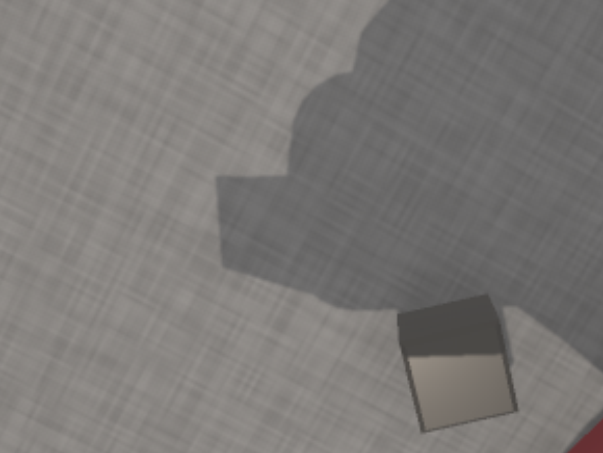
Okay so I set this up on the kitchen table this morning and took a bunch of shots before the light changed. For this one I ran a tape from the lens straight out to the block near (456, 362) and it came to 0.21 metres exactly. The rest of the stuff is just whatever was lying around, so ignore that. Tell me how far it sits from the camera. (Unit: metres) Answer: 0.21 metres
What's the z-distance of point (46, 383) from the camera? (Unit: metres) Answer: around 0.25 metres
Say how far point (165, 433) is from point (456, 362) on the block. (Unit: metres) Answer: around 0.09 metres
